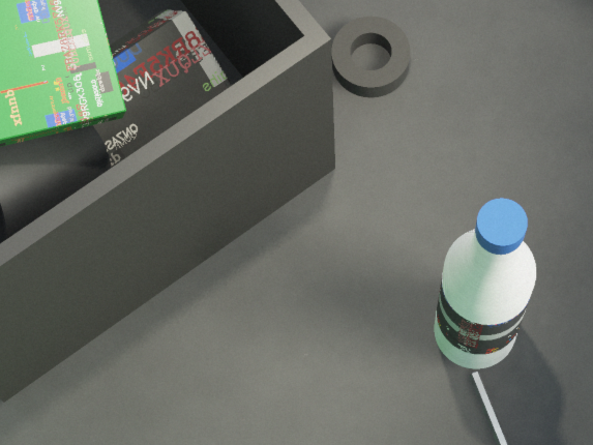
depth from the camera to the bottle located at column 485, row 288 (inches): 39.6
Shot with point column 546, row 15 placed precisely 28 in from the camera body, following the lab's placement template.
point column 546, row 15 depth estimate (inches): 28
